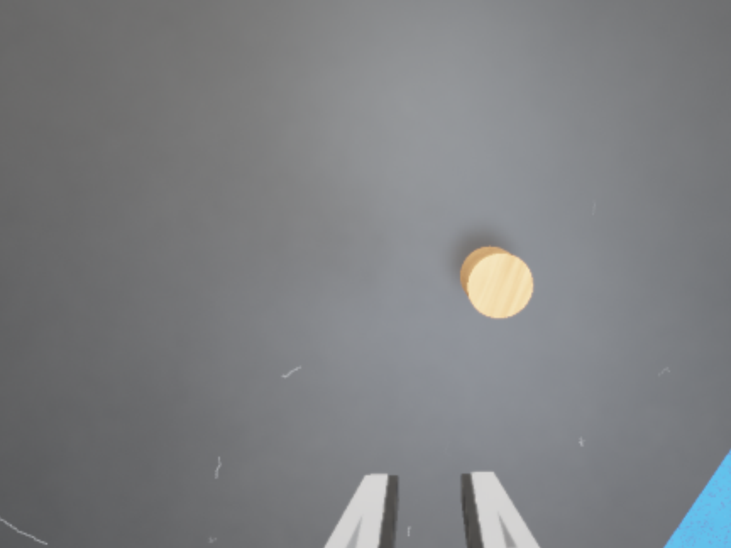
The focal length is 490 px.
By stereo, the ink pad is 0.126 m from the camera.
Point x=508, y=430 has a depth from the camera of 0.206 m.
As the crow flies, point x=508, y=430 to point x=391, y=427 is 0.05 m.
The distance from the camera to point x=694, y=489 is 0.206 m.
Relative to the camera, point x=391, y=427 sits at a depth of 0.208 m.
